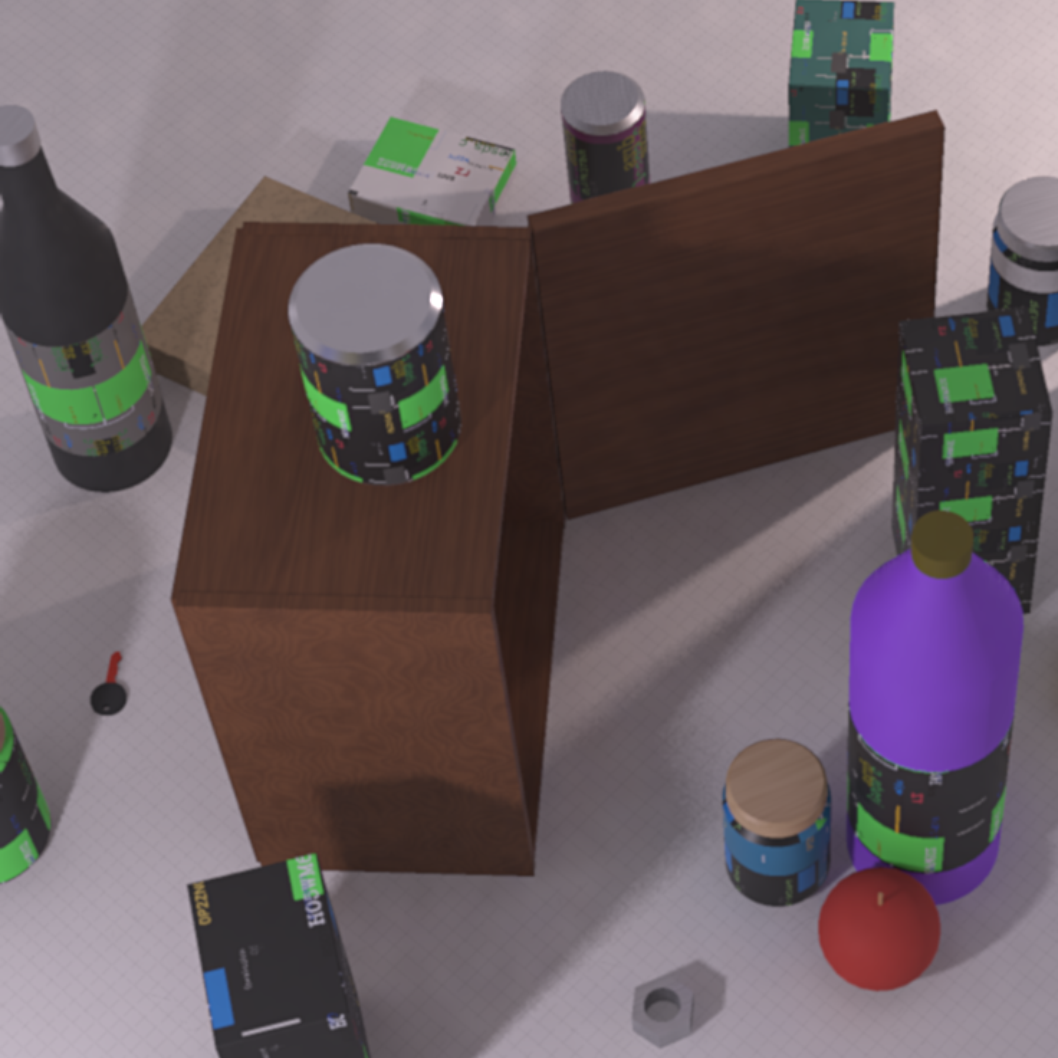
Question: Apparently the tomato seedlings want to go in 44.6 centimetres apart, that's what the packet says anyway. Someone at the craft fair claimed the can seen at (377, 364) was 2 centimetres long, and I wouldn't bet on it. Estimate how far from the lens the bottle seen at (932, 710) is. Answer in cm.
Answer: 149 cm

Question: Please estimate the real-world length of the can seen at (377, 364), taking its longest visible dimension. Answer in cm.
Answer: 13 cm

